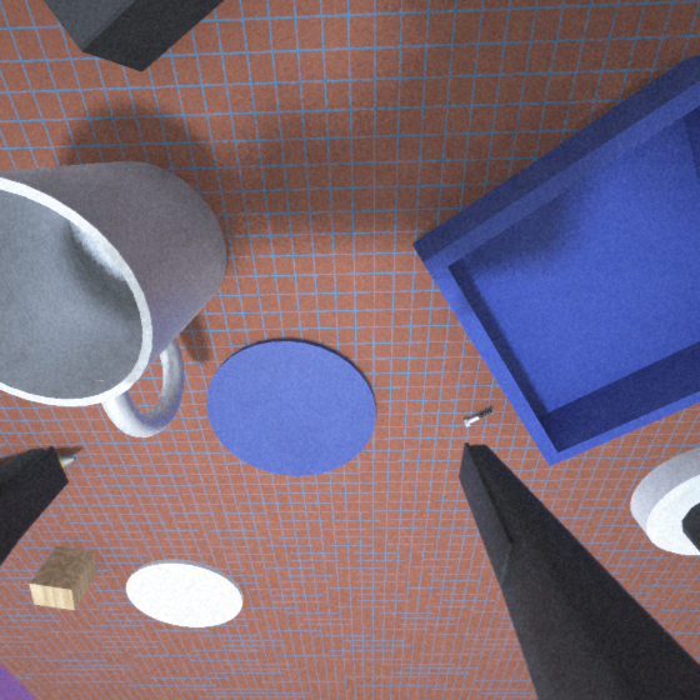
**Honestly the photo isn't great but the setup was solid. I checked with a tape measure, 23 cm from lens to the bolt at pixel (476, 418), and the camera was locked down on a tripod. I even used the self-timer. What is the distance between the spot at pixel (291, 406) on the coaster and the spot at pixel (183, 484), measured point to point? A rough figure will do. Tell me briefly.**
Straight line: 11 cm.

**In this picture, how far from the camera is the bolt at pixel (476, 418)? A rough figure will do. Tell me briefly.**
You said it's 23 cm.

